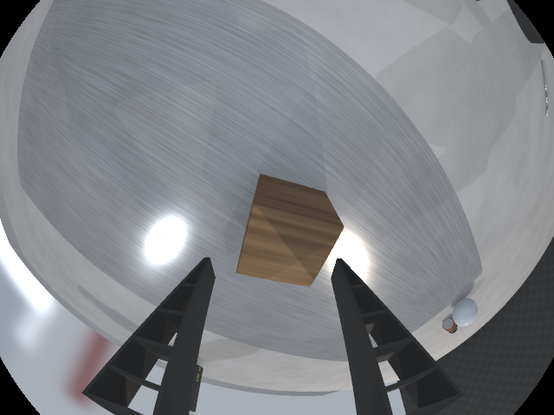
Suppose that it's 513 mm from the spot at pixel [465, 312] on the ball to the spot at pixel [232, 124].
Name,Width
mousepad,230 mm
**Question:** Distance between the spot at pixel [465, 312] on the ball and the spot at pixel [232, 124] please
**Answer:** 513 mm.

